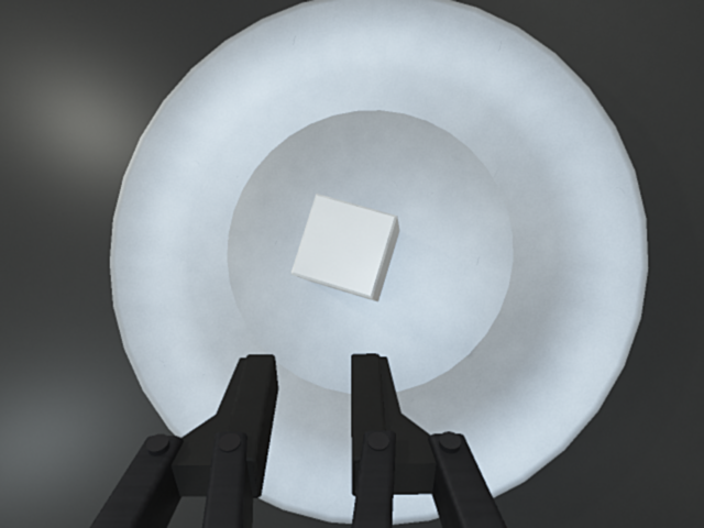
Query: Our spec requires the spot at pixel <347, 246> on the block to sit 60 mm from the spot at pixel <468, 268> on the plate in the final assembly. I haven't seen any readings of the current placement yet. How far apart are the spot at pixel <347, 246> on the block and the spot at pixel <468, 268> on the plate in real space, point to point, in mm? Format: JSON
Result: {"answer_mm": 63}
